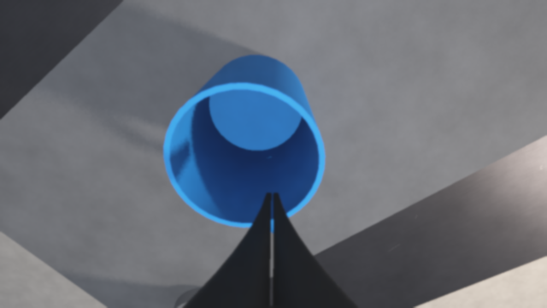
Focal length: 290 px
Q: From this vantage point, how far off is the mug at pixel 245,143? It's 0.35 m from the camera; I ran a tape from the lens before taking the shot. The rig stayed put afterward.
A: 0.35 m.
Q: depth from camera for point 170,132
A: 0.198 m.
